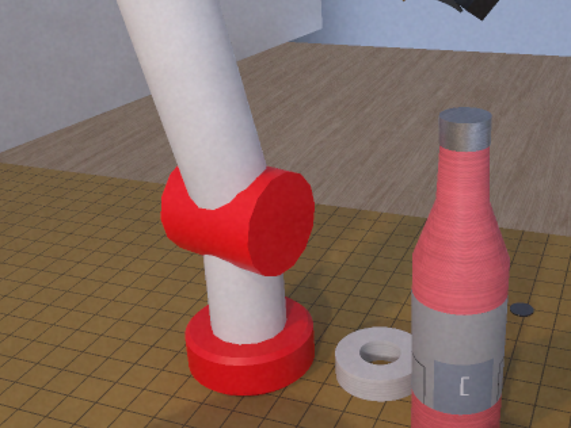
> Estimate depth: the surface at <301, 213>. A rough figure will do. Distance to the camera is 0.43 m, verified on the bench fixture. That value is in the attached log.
0.43 m
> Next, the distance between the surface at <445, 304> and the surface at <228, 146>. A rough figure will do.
approximately 0.13 m
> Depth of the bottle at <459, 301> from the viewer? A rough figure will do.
approximately 0.35 m
